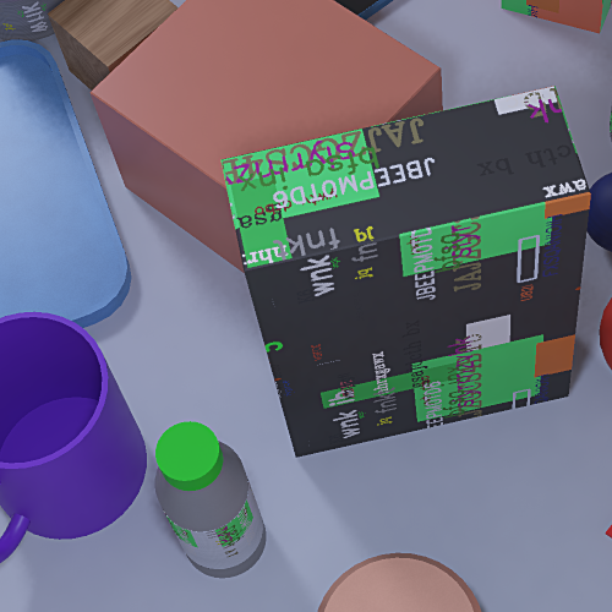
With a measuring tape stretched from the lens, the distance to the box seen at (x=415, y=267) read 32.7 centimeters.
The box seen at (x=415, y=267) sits 32.7 centimeters from the camera.
